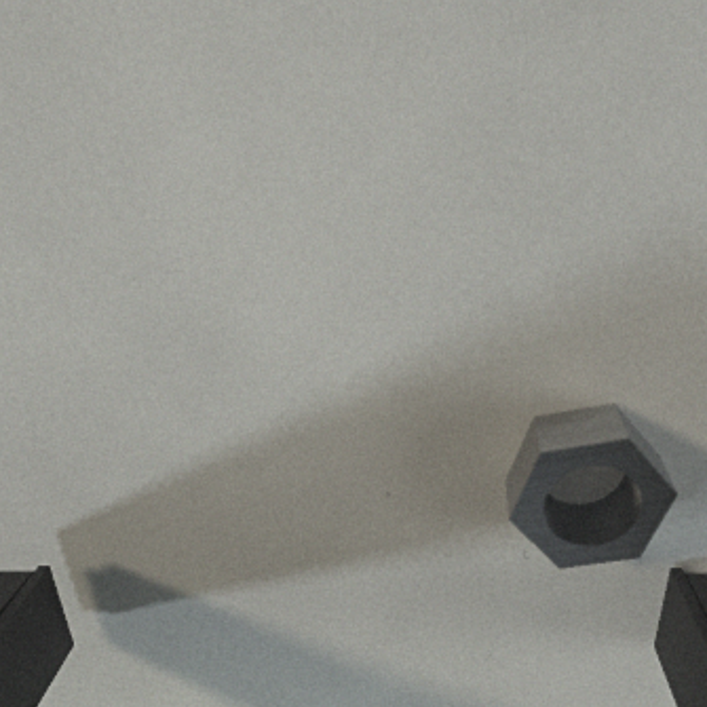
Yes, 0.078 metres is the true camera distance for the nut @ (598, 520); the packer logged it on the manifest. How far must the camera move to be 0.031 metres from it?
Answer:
0.047 metres
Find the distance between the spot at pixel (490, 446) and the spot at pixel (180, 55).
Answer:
0.049 metres
